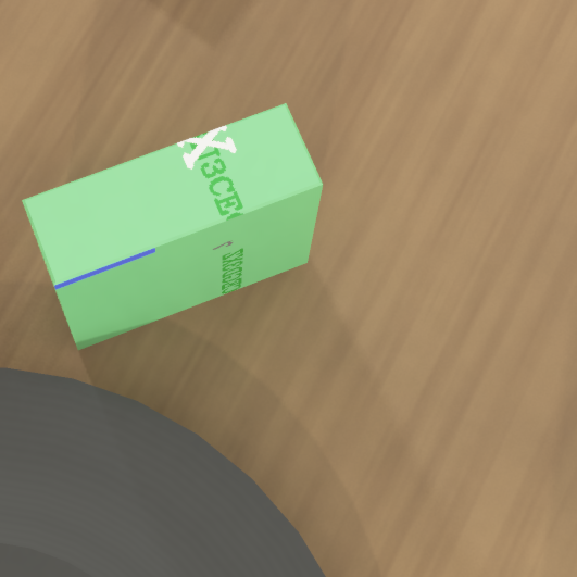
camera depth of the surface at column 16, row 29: 49.7 cm.
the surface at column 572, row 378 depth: 46.8 cm.
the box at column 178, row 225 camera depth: 39.9 cm.
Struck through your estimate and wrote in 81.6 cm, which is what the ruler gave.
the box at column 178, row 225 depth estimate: 81.6 cm.
